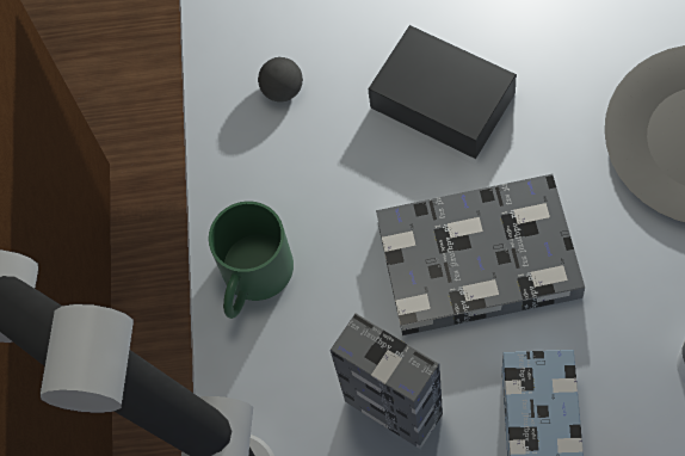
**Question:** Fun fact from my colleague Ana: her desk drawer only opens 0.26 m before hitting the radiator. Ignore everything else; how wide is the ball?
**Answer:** 0.05 m

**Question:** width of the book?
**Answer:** 0.19 m

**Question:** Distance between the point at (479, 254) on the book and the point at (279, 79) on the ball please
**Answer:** 0.3 m

